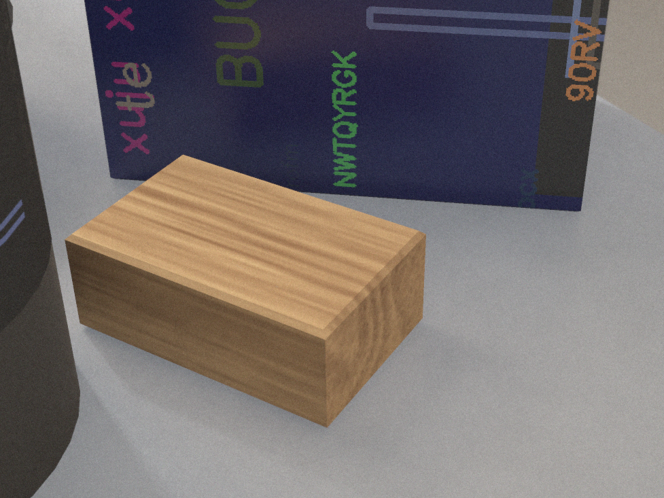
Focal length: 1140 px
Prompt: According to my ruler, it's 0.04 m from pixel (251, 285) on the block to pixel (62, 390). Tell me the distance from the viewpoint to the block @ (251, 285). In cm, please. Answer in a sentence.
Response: Measured from the camera, the block @ (251, 285) is 21.6 cm away.

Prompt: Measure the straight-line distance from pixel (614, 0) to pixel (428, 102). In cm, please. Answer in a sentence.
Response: The straight-line distance between pixel (614, 0) and pixel (428, 102) is 237 cm.

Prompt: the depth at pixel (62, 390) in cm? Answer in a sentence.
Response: The depth of pixel (62, 390) is 21 cm.

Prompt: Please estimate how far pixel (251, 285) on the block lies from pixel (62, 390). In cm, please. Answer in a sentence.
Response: Between pixel (251, 285) on the block and pixel (62, 390), the distance is 4 cm.

